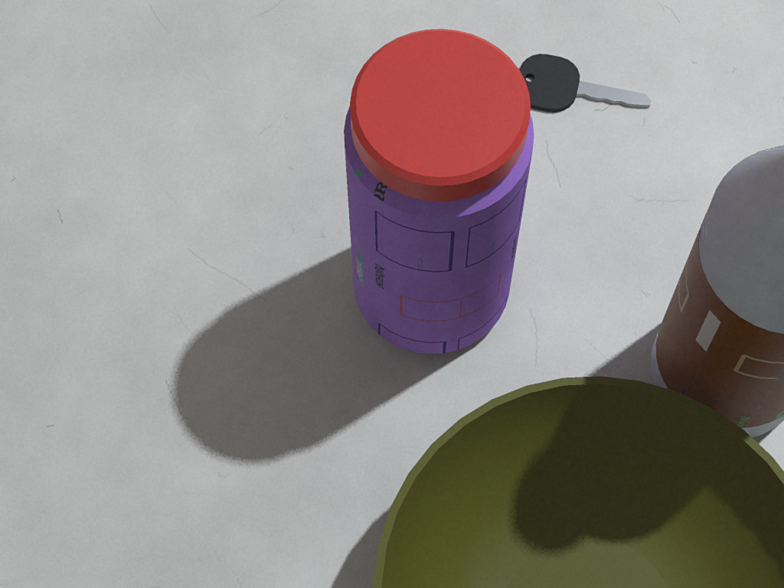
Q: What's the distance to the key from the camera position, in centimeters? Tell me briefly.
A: Close to 66.8cm.
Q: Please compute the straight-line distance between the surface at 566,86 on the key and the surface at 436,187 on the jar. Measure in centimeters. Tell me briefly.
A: Estimated: 19.6cm.
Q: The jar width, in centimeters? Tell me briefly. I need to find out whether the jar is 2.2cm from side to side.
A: Roughly 6cm.
